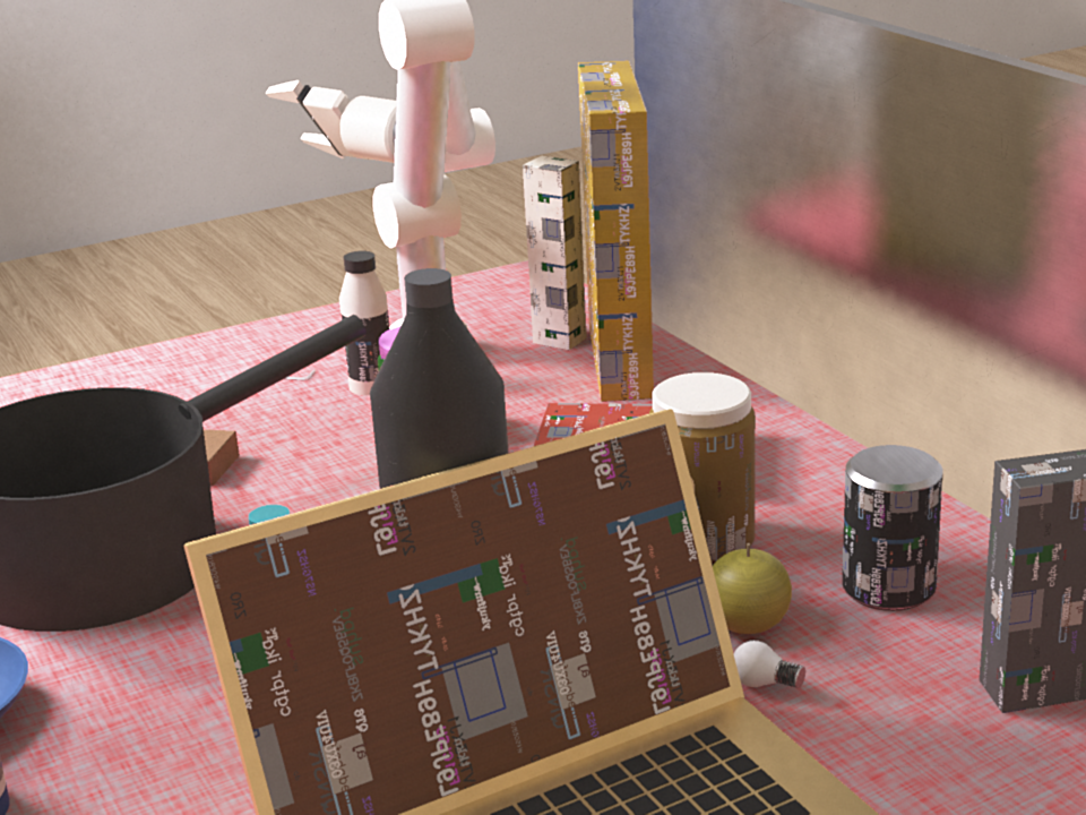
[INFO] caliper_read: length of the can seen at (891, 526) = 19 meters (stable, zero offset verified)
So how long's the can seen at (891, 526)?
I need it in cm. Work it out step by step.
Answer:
19 meters can't be right, so I'll go by the picture.
Distance from the camera ≈ 127.7 cm
Opposite edges: (889, 610), (895, 445)
Span in the image = √((895 − 889)² + (610 − 445)²) = 165 px
Focal length ≈ 1660 px
Physical span = distance from the camera × span in the image / focal length = 127.7 × 165 / 1660 = 12.7 cm
